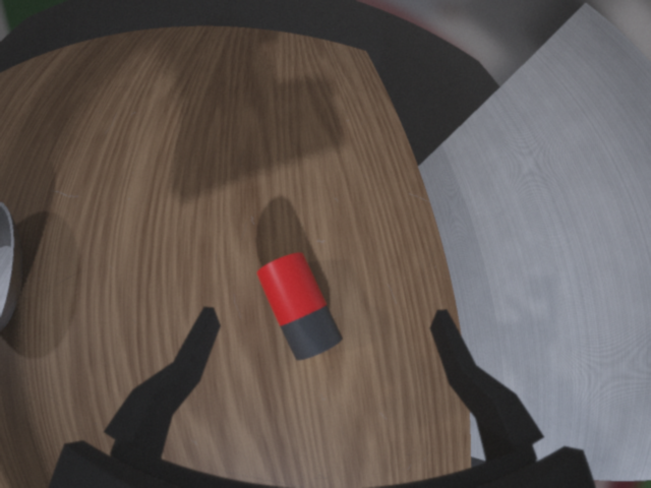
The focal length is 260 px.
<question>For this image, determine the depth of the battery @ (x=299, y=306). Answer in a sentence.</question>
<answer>The z-distance from the camera to the battery @ (x=299, y=306) is 0.143 m.</answer>
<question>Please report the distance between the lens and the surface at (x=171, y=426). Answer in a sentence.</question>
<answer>The camera is separated from the surface at (x=171, y=426) by 0.115 m.</answer>
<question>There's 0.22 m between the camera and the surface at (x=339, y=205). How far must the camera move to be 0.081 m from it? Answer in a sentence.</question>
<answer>That would be 0.139 m.</answer>
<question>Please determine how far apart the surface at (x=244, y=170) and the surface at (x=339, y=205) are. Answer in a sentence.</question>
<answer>The surface at (x=244, y=170) and the surface at (x=339, y=205) are 0.087 m apart.</answer>
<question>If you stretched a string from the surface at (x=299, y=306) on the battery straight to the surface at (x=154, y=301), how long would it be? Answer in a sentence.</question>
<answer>Measured point to point, the surface at (x=299, y=306) on the battery and the surface at (x=154, y=301) are 0.102 m apart.</answer>
